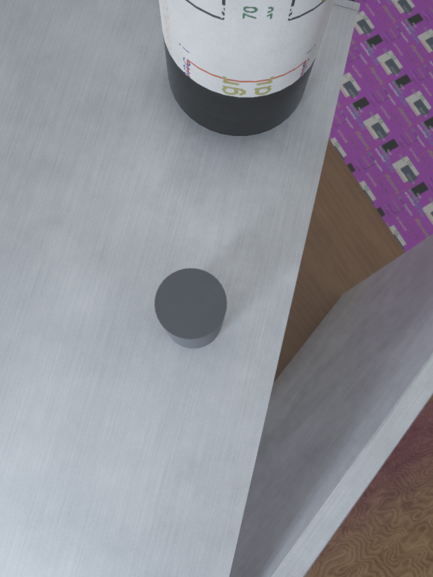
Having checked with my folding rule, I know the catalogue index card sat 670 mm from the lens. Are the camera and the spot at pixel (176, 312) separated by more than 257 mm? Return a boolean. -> false
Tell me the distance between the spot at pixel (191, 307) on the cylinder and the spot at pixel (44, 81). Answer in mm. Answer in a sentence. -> As the crow flies, the spot at pixel (191, 307) on the cylinder to the spot at pixel (44, 81) is 184 mm.
